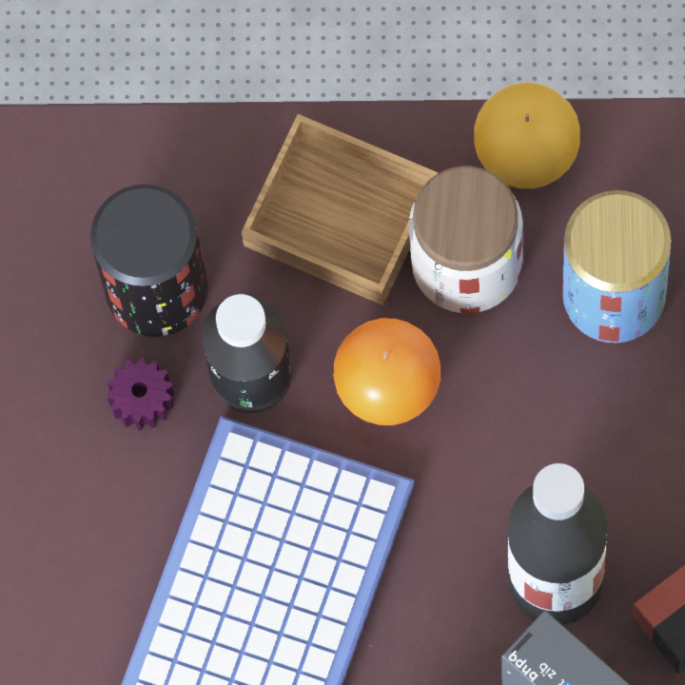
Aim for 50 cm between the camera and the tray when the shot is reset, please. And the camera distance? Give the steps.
Actual span ≈ 10.1 cm
Edge pixels: (267, 178), (409, 238)
Span in the image = √((409 - 267)² + (238 - 178)²) = 154 px
Focal length ≈ 5030 px
Depth = focal length · actual span / span in the image = 5030 · 10.1 / 154 = 329.9 cm
